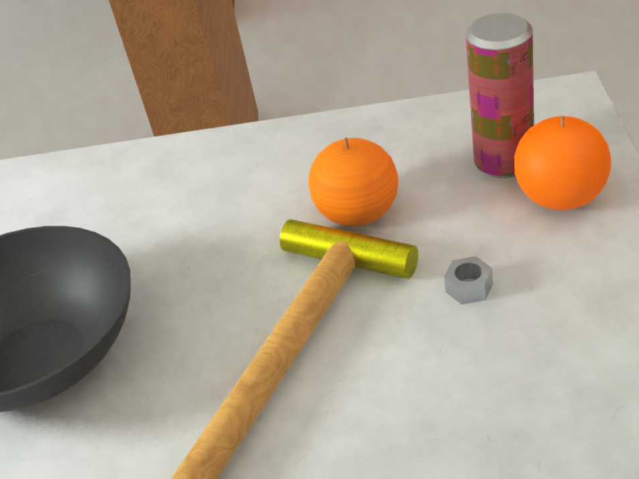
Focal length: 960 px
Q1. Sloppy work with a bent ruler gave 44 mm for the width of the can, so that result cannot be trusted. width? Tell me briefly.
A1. Roughly 51 mm.

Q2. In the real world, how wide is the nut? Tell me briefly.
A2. Probably around 36 mm.

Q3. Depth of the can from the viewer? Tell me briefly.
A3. Roughly 766 mm from the viewpoint.

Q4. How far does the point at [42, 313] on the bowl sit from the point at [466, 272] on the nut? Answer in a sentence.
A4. My estimate is 335 mm.

